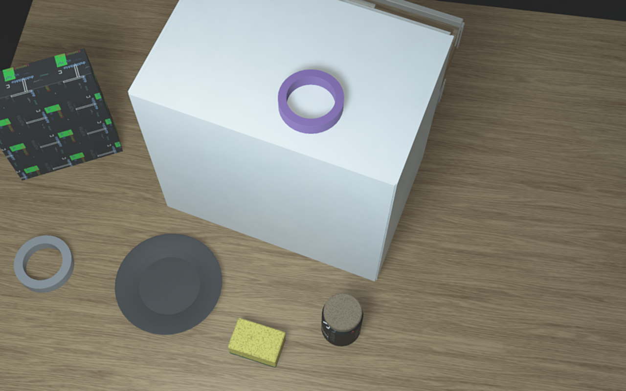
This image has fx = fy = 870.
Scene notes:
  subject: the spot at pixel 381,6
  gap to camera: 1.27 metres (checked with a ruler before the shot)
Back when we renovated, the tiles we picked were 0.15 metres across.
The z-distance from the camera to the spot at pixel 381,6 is 1.27 metres.
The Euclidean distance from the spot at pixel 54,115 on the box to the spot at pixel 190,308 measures 0.33 metres.
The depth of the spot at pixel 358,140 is 1.01 metres.
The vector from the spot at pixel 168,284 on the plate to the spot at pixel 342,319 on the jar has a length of 0.27 metres.
